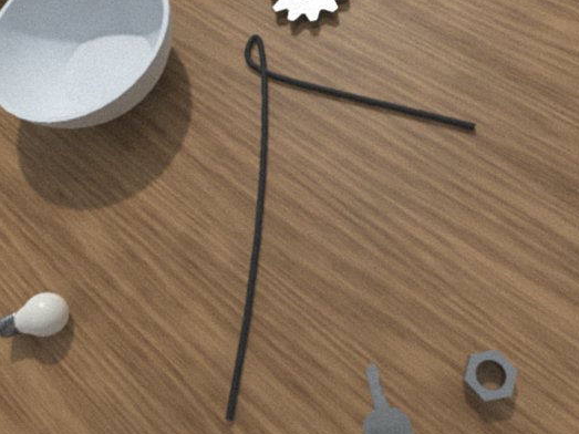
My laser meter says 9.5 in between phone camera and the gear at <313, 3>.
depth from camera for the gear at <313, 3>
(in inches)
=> 9.5 in.
